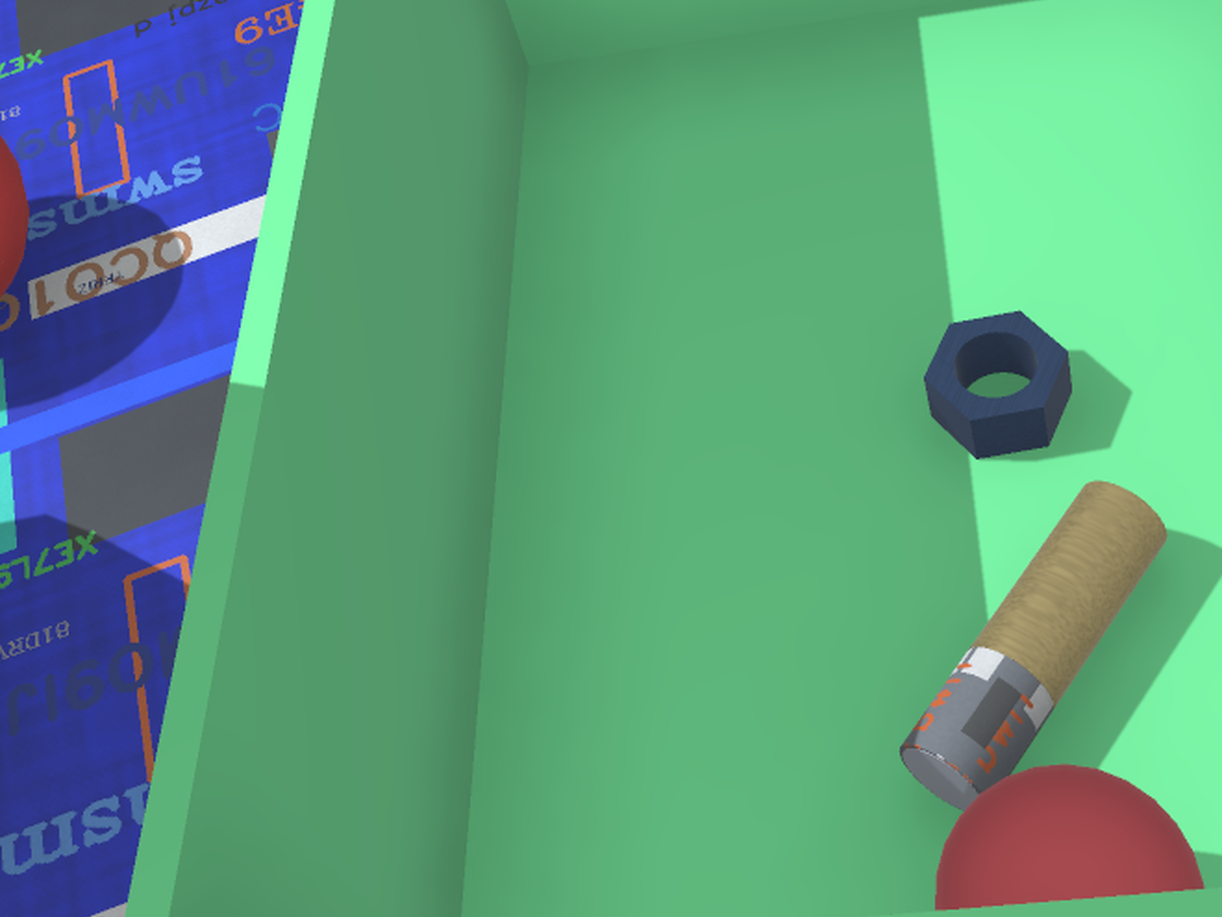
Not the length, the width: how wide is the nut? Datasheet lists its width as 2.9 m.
Roughly 2.9 cm. The 2.9 m figure must have the wrong number or unit.
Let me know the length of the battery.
Roughly 6.7 cm.
